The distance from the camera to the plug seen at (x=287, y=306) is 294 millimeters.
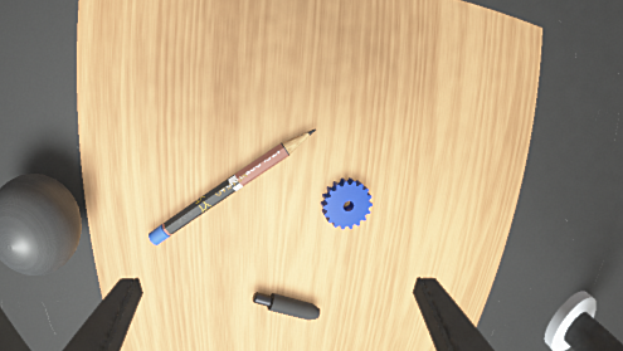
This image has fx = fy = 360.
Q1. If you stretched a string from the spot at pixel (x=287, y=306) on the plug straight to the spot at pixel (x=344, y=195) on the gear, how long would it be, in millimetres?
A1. Roughly 107 millimeters

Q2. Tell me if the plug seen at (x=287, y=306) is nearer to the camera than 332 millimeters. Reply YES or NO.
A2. YES

